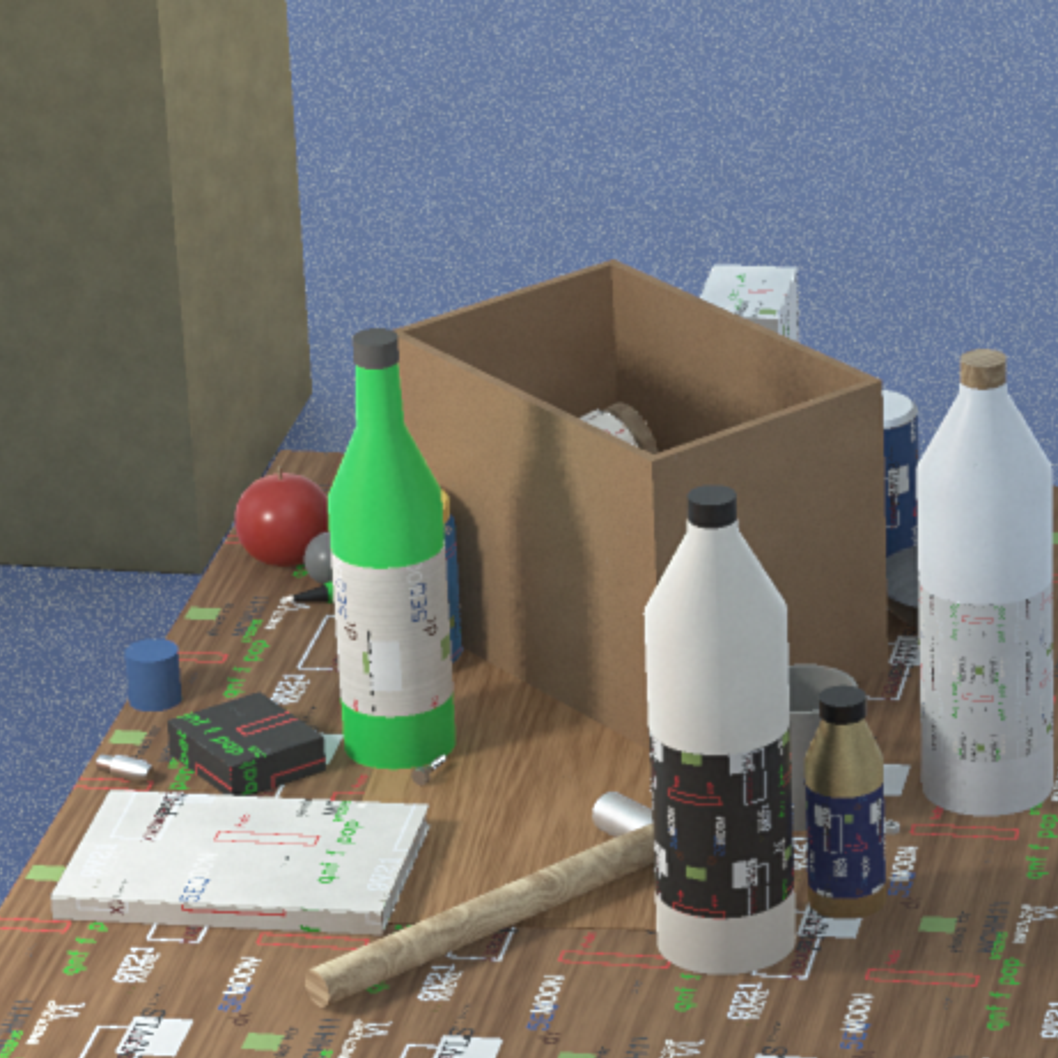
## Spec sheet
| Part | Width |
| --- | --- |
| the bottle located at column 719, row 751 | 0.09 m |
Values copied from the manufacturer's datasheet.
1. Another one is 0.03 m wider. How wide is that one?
0.12 m
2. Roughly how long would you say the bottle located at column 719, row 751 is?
About 0.34 m
